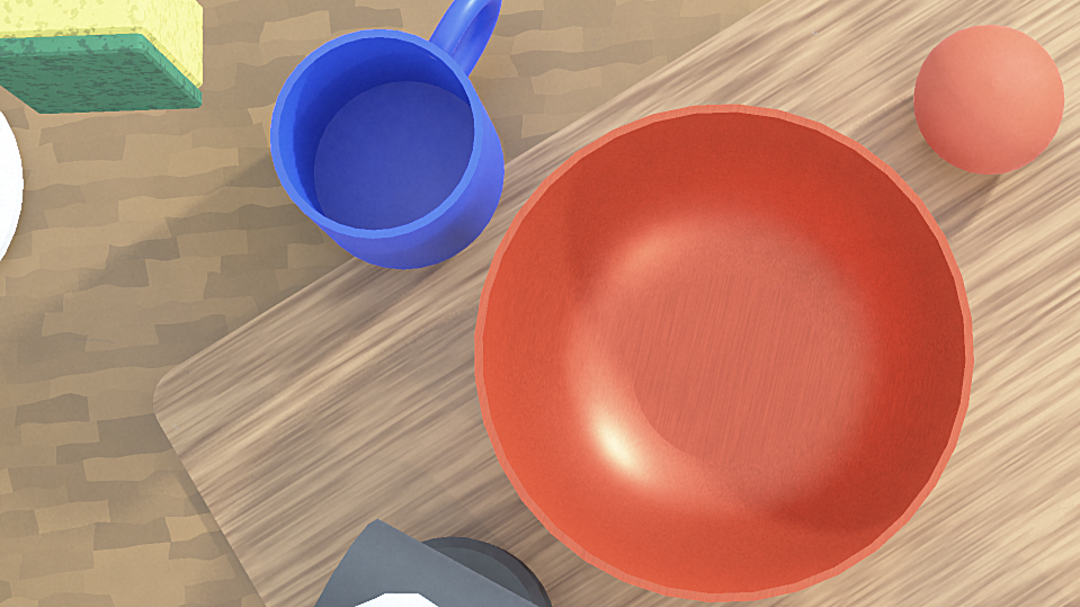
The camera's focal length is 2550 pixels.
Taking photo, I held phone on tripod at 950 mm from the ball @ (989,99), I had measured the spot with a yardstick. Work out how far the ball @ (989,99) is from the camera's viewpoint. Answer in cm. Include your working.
Depth = 95.0 cm (as stated)
So the depth is 95.0 cm.
